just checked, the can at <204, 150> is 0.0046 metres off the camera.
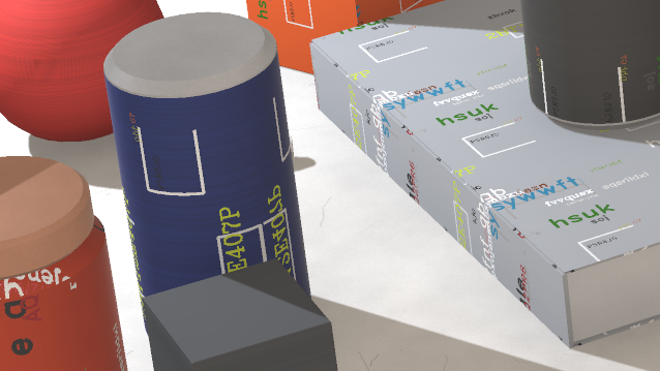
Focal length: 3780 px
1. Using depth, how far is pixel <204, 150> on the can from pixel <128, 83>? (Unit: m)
around 0.04 metres
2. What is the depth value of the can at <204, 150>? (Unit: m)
About 1.41 metres, going by the photo. Is 0.0046 metres a typo?
